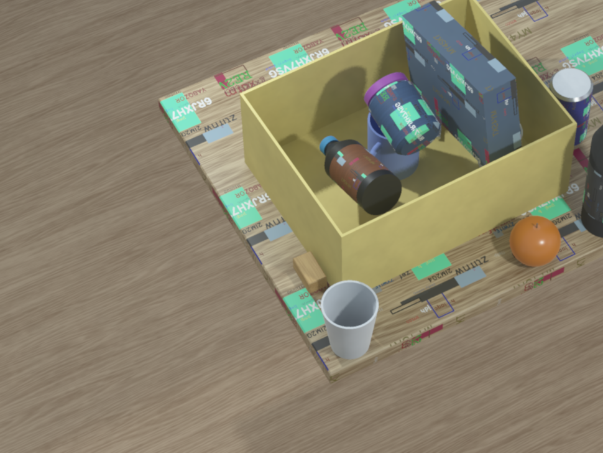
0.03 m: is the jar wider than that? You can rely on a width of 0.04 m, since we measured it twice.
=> yes
